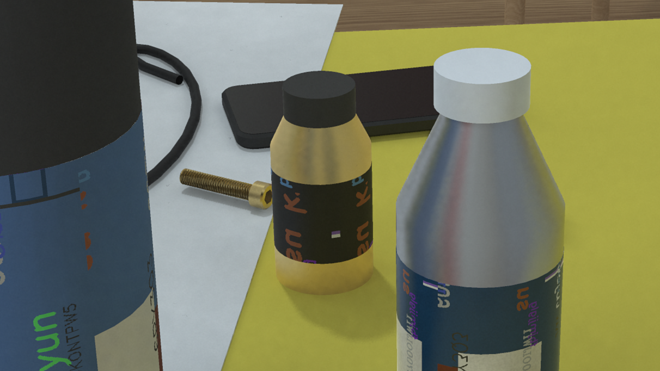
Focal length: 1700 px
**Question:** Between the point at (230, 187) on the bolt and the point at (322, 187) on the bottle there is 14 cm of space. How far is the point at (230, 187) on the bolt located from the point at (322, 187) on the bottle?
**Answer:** 14 cm

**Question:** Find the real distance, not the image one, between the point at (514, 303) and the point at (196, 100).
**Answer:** It comes to 51.4 cm.

